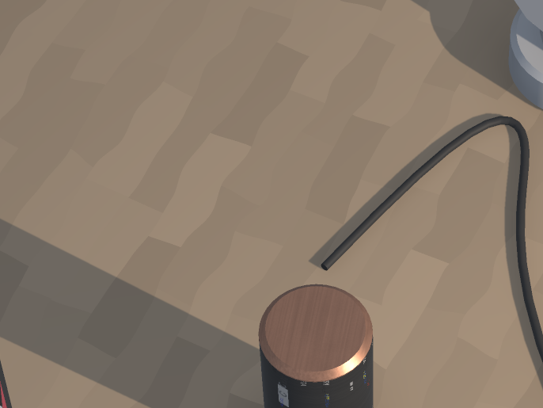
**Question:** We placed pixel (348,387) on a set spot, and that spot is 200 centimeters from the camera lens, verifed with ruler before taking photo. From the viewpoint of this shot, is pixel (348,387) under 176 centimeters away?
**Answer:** no

